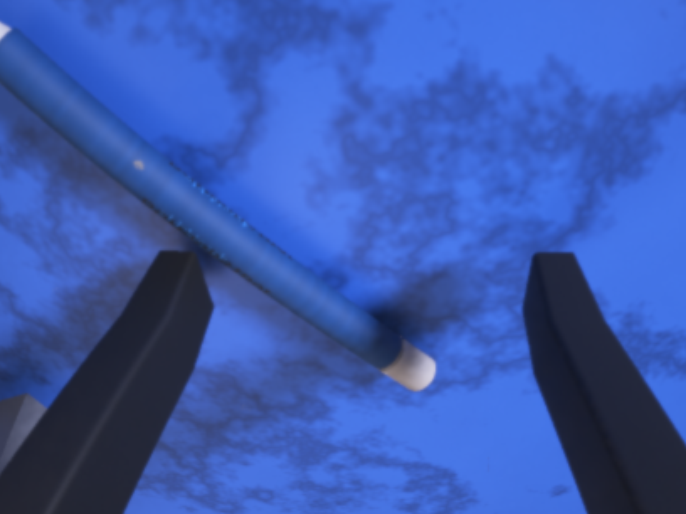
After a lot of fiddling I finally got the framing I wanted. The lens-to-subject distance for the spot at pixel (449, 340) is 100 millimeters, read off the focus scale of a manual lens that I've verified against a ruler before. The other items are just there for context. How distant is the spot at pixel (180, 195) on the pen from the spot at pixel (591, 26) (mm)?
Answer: 58
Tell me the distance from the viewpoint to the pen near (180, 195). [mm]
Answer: 74
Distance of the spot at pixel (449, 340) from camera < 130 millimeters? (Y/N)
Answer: Y
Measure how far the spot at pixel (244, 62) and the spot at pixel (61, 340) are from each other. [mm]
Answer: 75
